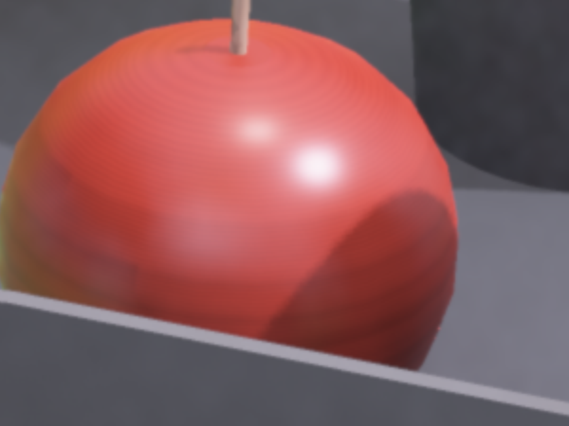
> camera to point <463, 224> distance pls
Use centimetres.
66.9 centimeters
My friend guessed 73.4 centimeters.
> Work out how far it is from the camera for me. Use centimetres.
66.9 centimeters
